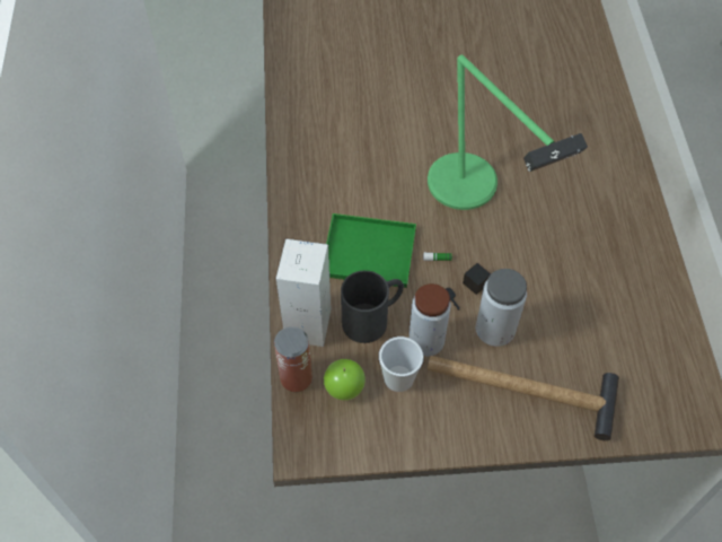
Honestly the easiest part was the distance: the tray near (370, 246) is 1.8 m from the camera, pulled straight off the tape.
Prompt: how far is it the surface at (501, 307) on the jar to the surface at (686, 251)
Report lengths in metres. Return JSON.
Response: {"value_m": 0.5}

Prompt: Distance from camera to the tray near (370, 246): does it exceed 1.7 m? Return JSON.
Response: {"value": true}

